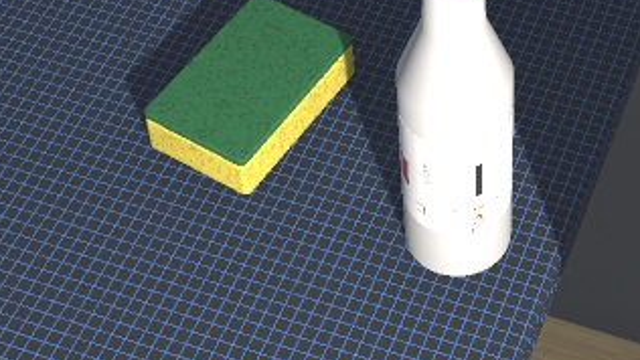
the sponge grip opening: 7.8 cm
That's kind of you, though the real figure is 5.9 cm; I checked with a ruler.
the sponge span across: 5.9 cm
